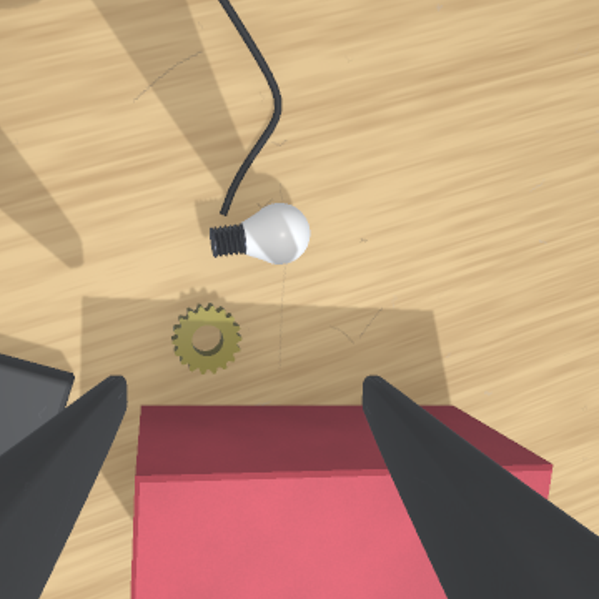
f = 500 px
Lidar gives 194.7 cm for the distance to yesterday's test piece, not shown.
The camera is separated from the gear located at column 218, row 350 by 19.4 cm.
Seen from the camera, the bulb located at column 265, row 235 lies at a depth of 18 cm.
